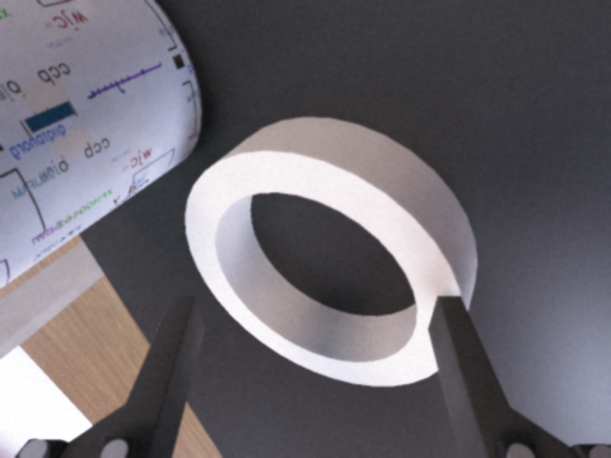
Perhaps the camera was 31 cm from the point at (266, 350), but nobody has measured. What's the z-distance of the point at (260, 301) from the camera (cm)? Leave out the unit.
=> 17
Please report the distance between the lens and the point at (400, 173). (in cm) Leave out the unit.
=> 10.9
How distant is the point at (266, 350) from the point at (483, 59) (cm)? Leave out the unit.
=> 18.5
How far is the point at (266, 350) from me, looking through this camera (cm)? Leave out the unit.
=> 23
